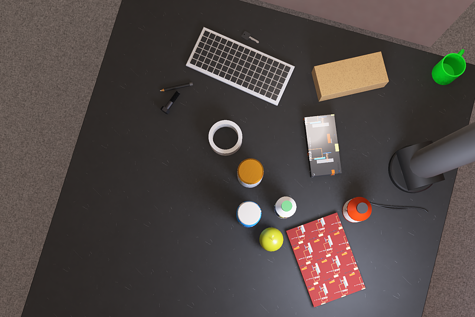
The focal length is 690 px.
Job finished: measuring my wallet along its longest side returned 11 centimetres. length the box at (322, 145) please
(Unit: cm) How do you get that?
Depth ≈ 202.3 cm
Edge pixels: (318, 115), (326, 175)
Size in the image = √((326 − 318)² + (175 − 115)²) = 61 px
Real size = depth × size in the image / focal length = 202.3 × 61 / 690 = 17.9 cm
